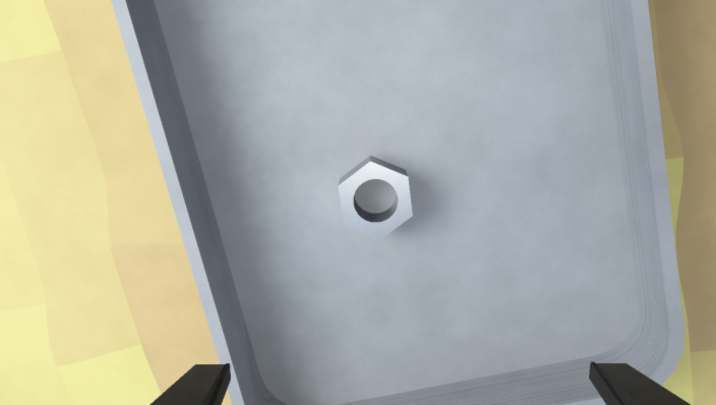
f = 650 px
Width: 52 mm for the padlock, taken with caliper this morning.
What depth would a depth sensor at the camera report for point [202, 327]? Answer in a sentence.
It's 401 mm away.
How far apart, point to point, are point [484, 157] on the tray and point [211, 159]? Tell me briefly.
Close to 157 mm.
